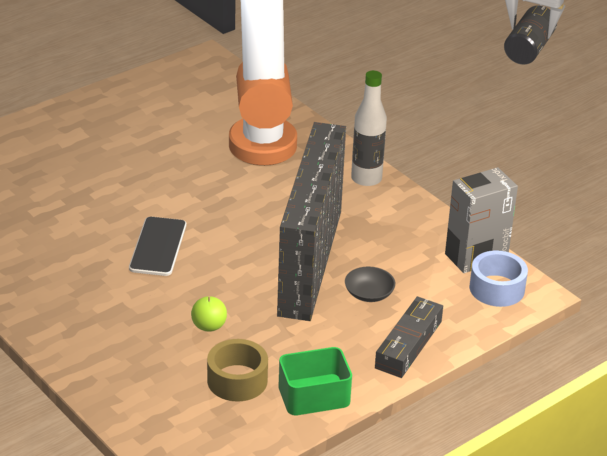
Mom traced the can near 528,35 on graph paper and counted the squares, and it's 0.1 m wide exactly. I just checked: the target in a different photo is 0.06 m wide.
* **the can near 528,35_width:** 0.1 m
